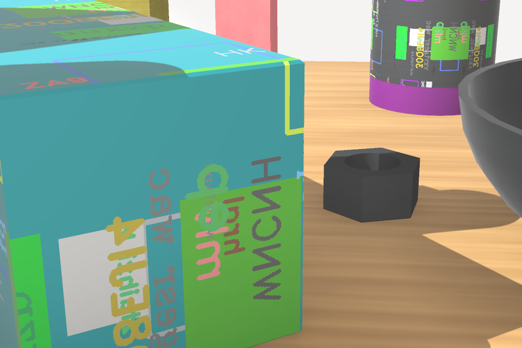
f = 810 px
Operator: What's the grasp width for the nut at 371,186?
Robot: around 3.4cm
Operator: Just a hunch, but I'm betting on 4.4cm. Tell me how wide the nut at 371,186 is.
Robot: around 3.4cm
